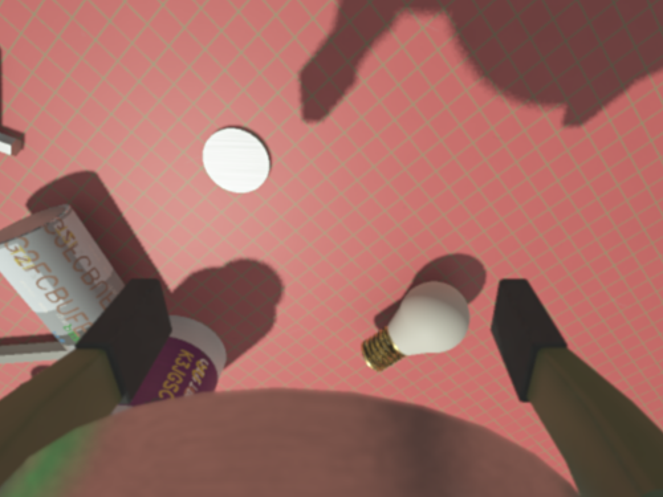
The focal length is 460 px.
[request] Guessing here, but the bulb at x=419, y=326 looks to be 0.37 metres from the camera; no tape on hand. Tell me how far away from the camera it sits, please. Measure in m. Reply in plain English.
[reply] 0.18 metres or so.
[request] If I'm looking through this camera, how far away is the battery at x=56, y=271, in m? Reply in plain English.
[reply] Roughly 0.18 metres from the viewpoint.
